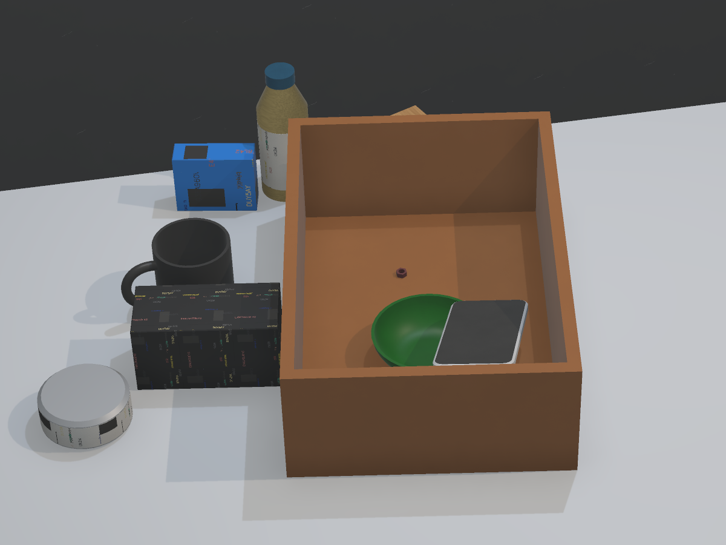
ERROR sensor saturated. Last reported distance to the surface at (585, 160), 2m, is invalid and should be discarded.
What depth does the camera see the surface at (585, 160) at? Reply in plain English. The camera depth at the surface at (585, 160) is 2.3m.
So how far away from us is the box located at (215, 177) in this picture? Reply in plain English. In camera coordinates, the box located at (215, 177) has a depth of 2.2m.
